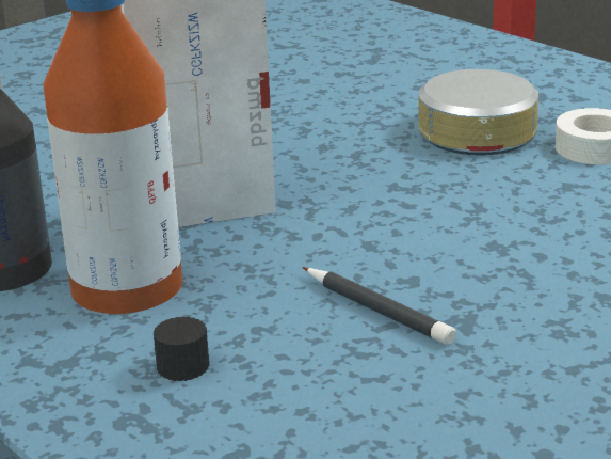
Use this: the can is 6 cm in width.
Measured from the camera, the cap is 46 cm away.
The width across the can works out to 6 cm.
